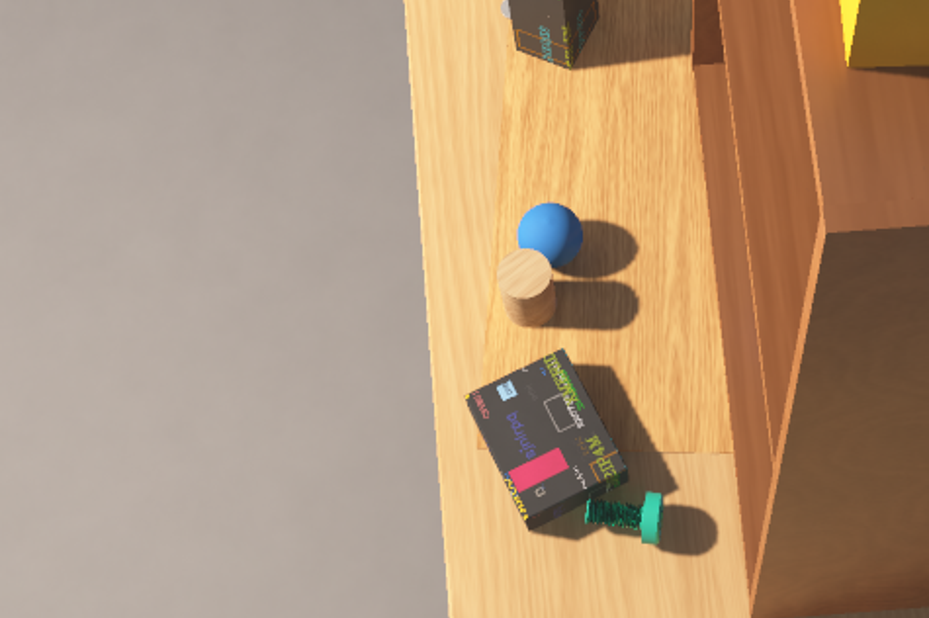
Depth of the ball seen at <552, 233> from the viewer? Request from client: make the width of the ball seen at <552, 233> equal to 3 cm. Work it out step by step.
Real size ≈ 4.1 cm
Edge pixels: (524, 215), (579, 249)
Apparent size = √((579 - 524)² + (249 - 215)²) = 65 px
Focal length ≈ 1570 px
Distance = focal length · real size / apparent size = 1570 · 4.1 / 65 = 99.0 cm
